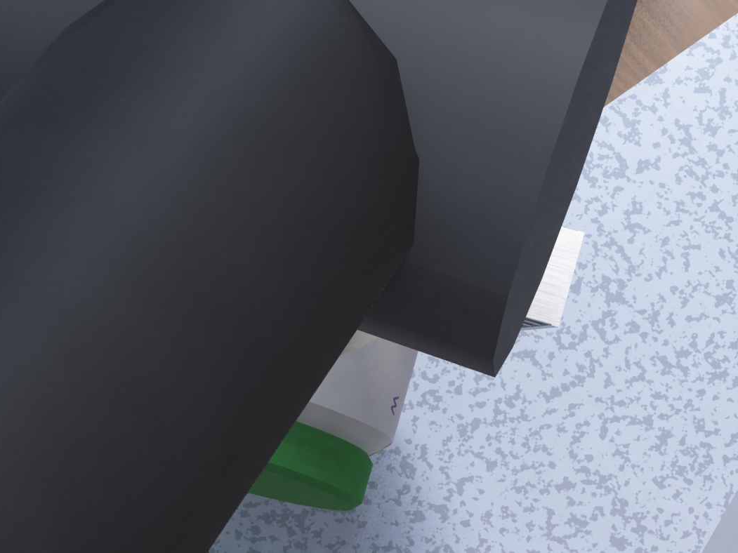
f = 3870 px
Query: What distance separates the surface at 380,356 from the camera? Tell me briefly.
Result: Roughly 102.5 centimetres.
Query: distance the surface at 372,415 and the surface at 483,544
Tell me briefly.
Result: Around 10.1 centimetres, point to point.
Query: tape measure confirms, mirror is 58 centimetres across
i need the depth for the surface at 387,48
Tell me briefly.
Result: Maybe 70.7 centimetres.
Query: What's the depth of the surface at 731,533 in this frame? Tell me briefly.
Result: 103.7 centimetres.
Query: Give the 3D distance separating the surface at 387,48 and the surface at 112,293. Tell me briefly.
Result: Straight line: 10.2 centimetres.
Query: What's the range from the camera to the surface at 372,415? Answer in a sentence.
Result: I'd estimate 102.5 centimetres.
